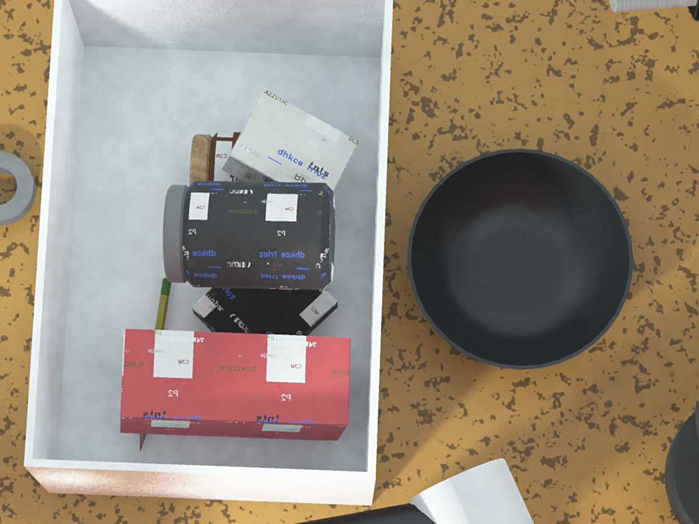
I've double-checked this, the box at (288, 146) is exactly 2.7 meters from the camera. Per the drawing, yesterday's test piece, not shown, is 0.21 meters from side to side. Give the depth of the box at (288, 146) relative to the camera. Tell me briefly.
You said it's 2.7 meters.
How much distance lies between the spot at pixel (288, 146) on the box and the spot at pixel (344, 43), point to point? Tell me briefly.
It comes to 0.19 meters.
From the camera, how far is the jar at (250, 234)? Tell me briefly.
That's 2.59 meters.
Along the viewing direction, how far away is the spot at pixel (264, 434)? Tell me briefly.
2.72 meters from the camera.
